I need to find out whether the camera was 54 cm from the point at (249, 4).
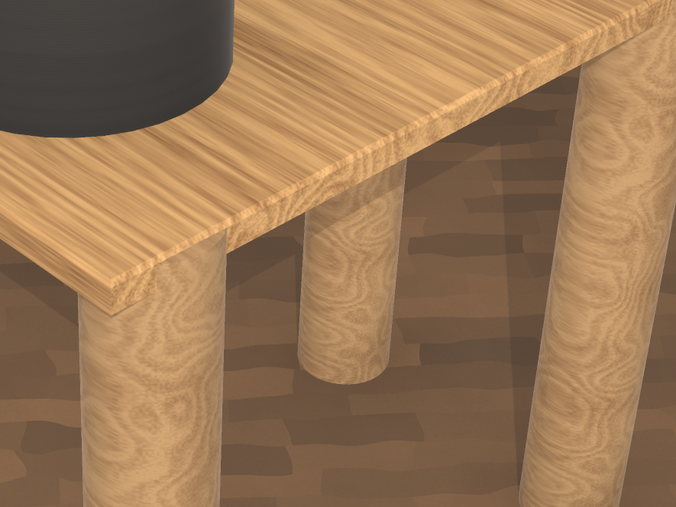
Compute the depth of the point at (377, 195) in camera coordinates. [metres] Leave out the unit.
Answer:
0.552
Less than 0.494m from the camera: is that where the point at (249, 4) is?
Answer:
yes
